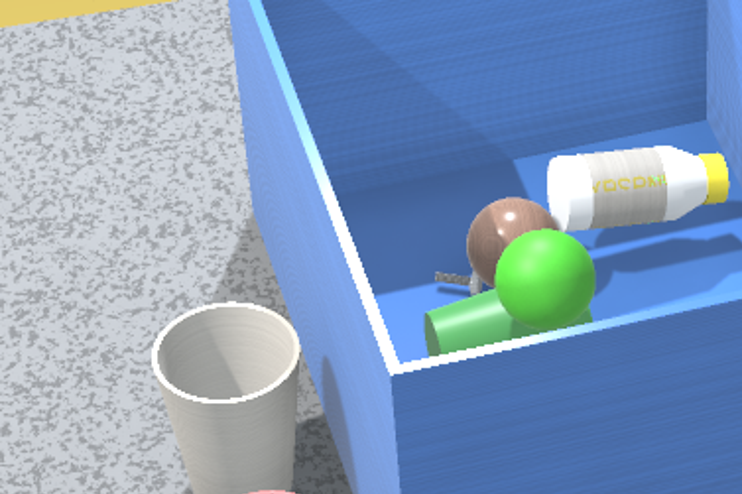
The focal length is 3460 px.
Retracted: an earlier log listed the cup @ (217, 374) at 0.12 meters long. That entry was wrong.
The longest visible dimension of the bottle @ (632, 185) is 0.11 meters.
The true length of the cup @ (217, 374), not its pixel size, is 0.11 meters.
